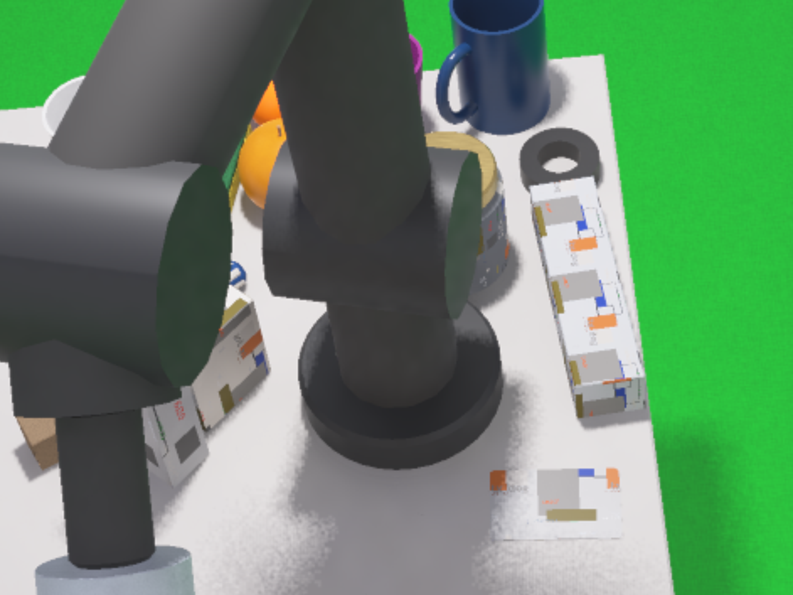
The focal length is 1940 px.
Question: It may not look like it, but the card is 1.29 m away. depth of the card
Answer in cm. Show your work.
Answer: Distance from the camera = 129.0 cm (from the question)
So the depth is 129.0 cm.
